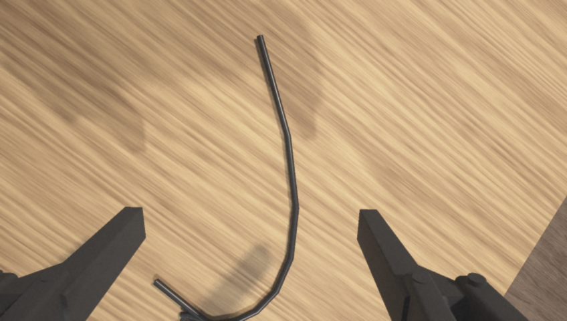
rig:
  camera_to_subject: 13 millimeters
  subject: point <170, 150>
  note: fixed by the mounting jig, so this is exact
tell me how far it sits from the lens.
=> I think there's been a mix-up: it looks like 189 millimeters, not 13 millimeters.
